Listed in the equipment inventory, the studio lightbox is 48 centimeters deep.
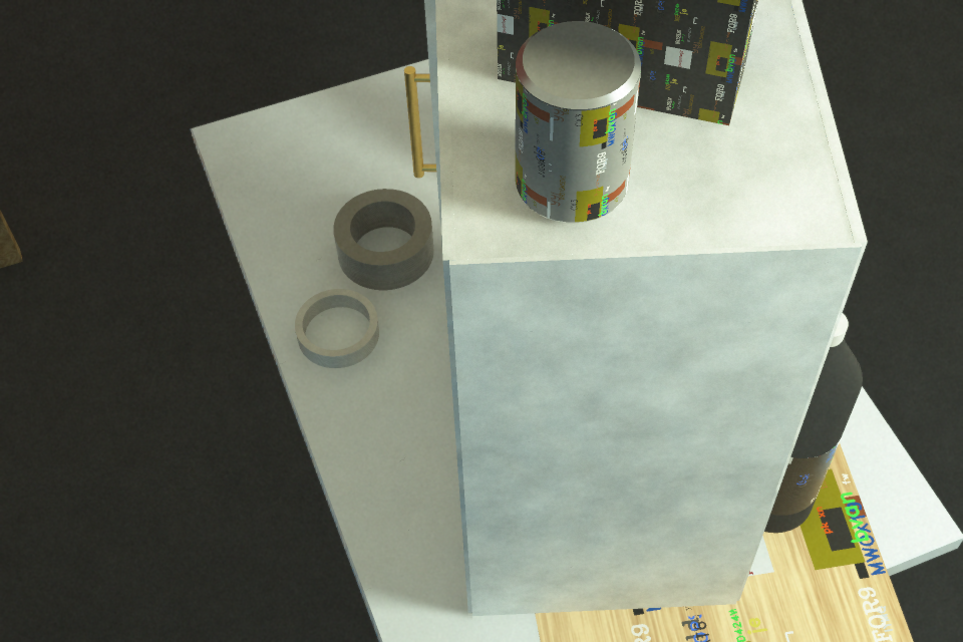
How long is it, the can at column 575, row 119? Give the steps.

Depth ≈ 79.8 cm
Opposite edges: (578, 21), (578, 222)
Apparent size = 222 − 21 = 201 px
Focal length ≈ 1290 px
Real size = depth × apparent size ÷ focal length = 79.8 × 201 ÷ 1290 = 12.4 cm
